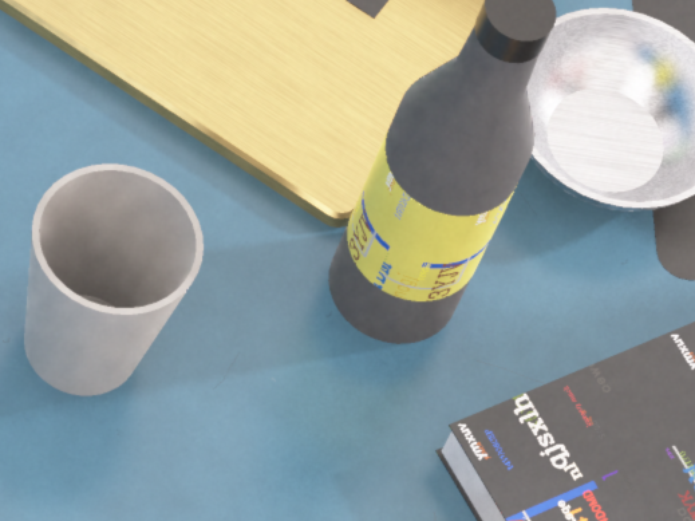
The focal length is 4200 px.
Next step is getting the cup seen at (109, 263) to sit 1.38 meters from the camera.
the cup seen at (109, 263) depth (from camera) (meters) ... 1.83
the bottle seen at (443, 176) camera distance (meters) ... 1.76
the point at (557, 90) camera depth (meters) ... 1.96
